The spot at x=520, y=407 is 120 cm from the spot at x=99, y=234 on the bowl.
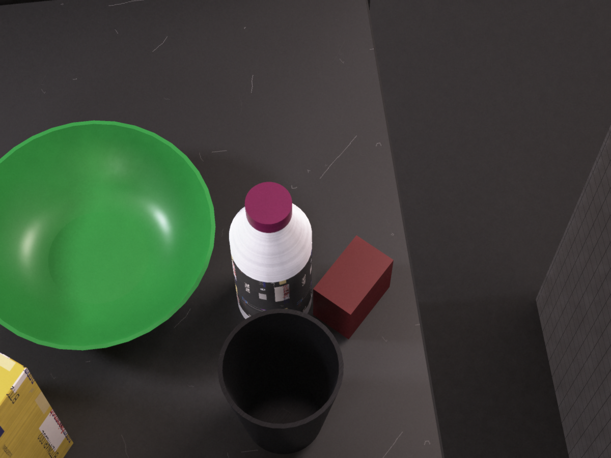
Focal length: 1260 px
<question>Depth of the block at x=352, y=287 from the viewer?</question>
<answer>around 108.8 cm</answer>
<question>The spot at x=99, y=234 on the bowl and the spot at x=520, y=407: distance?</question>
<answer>120 cm</answer>
